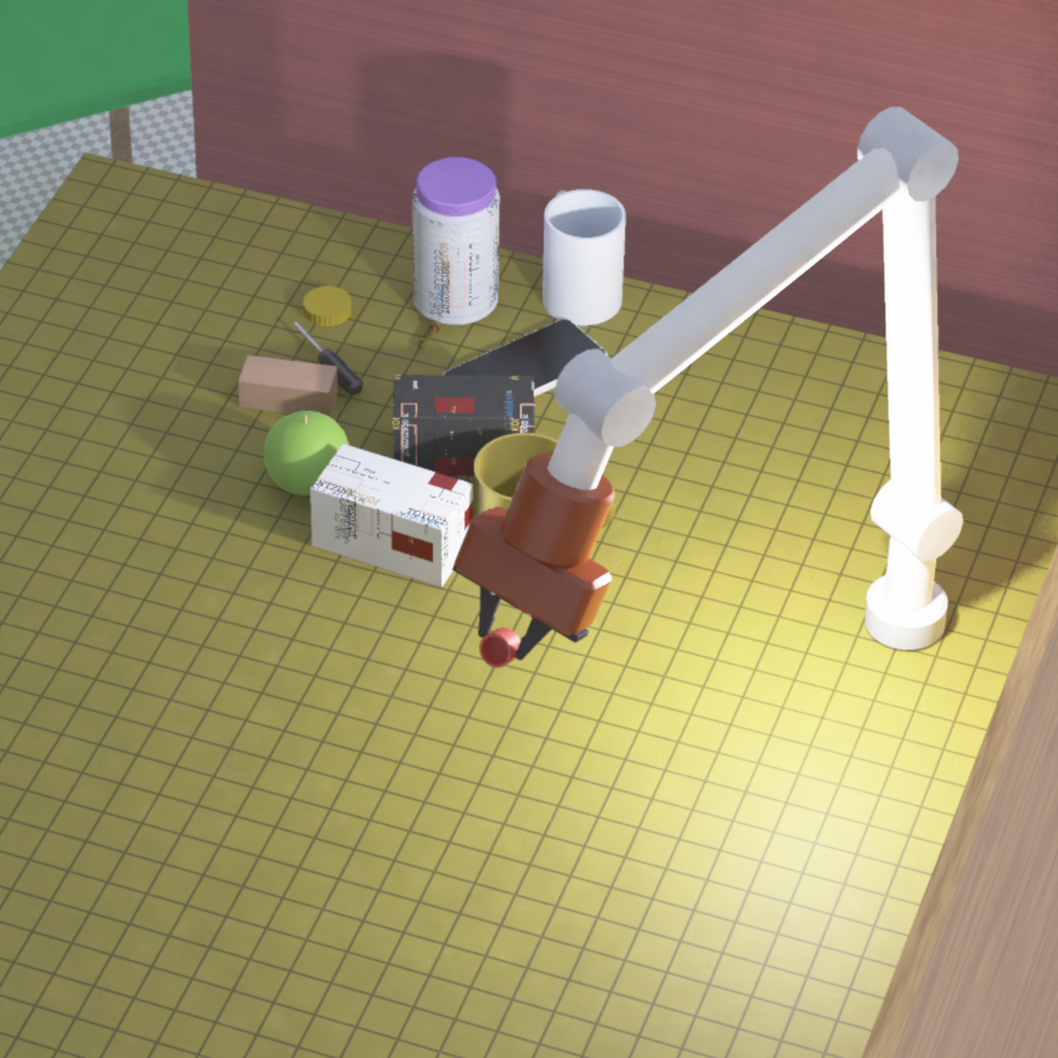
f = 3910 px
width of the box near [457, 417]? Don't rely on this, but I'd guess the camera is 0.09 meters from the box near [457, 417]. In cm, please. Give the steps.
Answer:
Distance from the camera ≈ 354.1 cm
Opposite edges: (393, 425), (533, 425)
Size in pixels = 533 − 393 = 140 px
Real size = distance from the camera × size in pixels / focal length = 354.1 × 140 / 3910 = 12.7 cm
